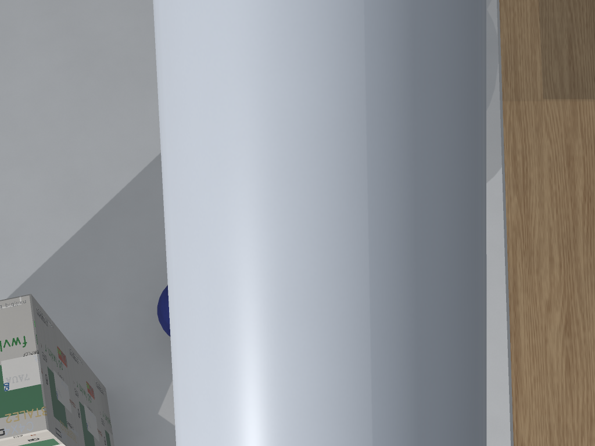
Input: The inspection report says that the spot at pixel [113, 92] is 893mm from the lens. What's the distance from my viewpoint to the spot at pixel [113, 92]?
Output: 893mm
